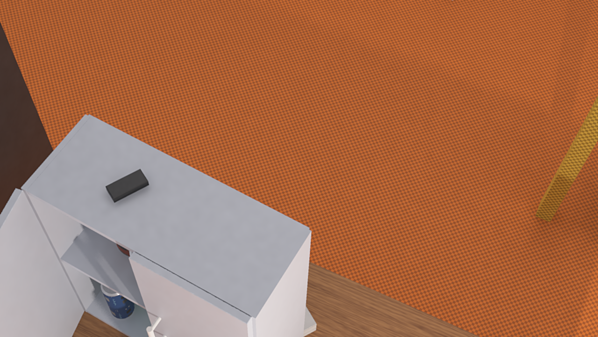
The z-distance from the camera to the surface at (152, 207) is 1.4 m.
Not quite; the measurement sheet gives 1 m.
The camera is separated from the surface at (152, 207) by 1 m.
